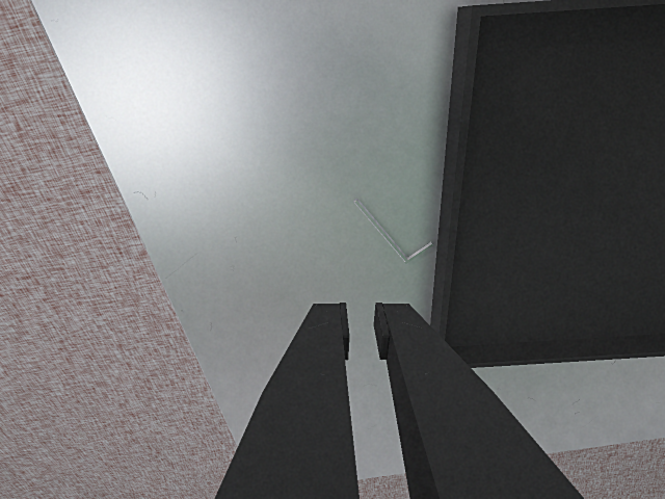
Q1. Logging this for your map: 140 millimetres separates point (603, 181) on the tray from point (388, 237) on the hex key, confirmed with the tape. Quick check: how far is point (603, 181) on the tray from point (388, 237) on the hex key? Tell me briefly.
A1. Straight line: 140 millimetres.

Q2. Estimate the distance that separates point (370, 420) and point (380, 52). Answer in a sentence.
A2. I get 301 millimetres.

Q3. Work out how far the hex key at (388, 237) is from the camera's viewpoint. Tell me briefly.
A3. Depth: 276 millimetres.

